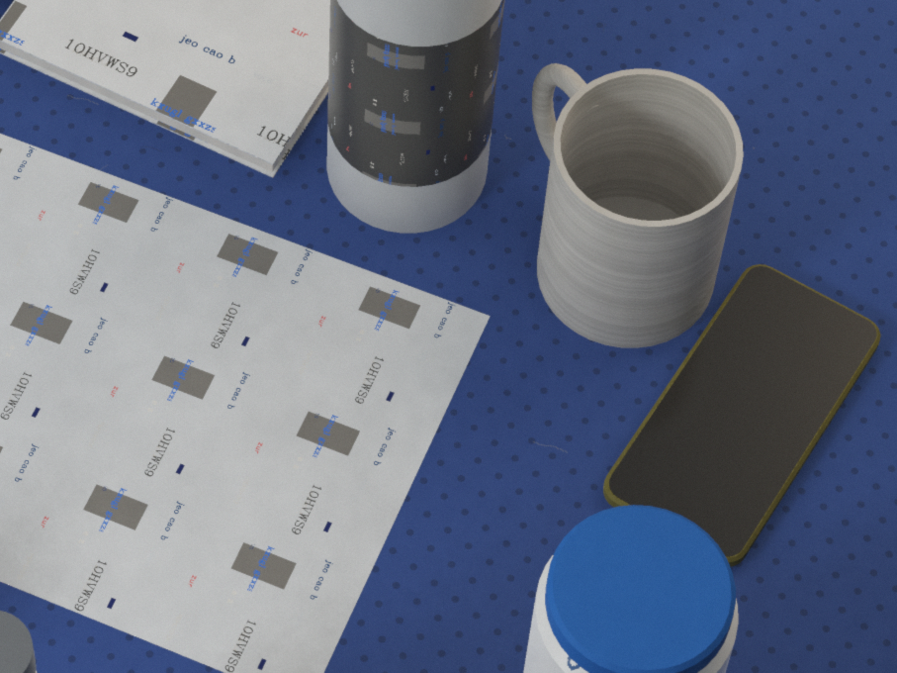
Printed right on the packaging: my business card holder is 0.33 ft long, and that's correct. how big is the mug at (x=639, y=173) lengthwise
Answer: approximately 0.4 ft
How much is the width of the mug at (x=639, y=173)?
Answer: approximately 0.3 ft
